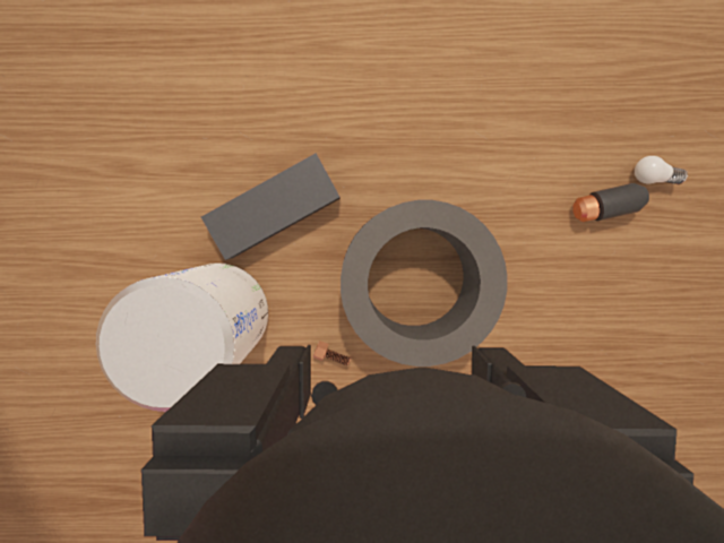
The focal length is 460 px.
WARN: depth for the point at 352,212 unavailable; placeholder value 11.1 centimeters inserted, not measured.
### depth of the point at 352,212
34.8 centimeters

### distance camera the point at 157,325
24.1 centimeters

